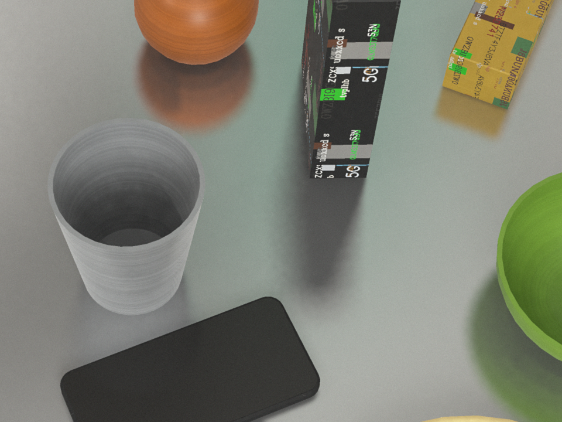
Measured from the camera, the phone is 860 millimetres away.
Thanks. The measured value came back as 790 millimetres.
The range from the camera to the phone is 790 millimetres.
